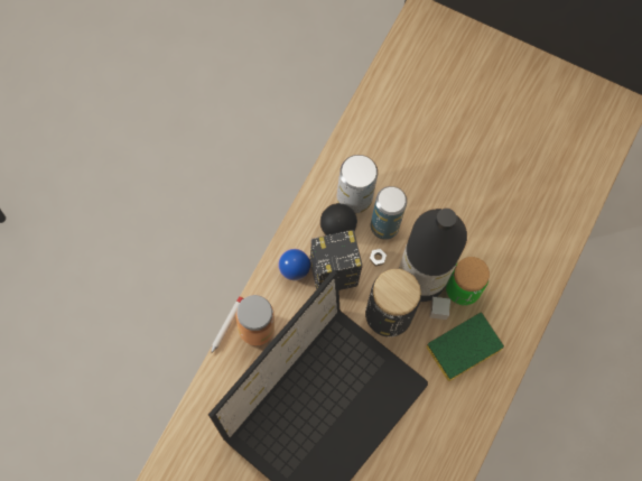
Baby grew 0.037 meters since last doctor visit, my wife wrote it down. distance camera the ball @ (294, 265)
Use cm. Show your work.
Real size ≈ 5.3 cm
Opposite edges: (279, 264), (309, 264)
Size in pixels = 309 − 279 = 30 px
Focal length ≈ 1050 px
Distance from the camera = focal length × real size / size in pixels = 1050 × 5.3 / 30 = 185.5 cm
